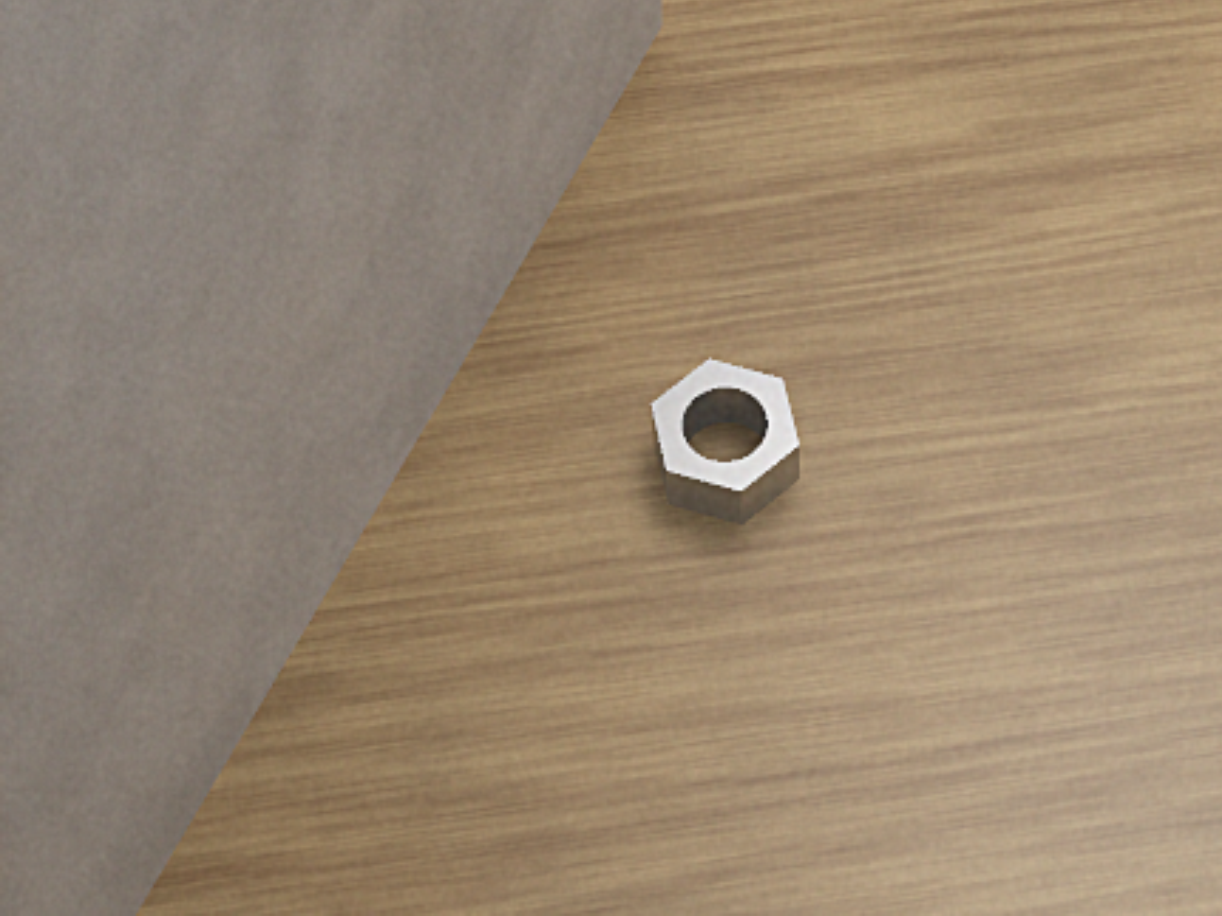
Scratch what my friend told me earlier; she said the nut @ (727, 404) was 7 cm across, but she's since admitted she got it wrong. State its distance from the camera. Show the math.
True span ≈ 3.3 cm
Endpoints: (657, 458), (793, 426)
Span in pixels = √((793 − 657)² + (458 − 426)²) = 140 px
Focal length ≈ 4970 px
Distance = focal length × true span ÷ span in pixels = 4970 × 3.3 ÷ 140 = 117.2 cm
